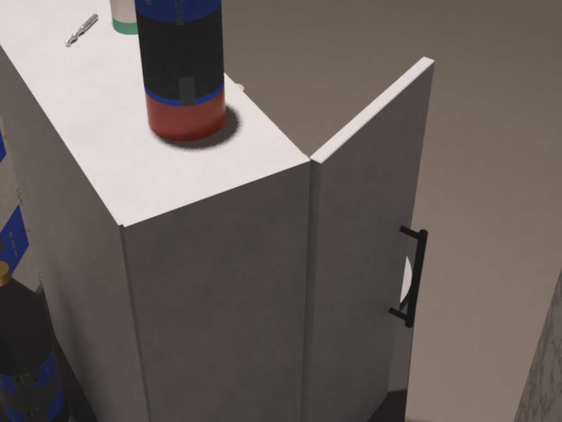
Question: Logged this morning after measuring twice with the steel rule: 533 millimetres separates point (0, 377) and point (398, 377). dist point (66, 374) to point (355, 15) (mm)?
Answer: 2637 mm

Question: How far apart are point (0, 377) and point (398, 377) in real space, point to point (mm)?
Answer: 533 mm

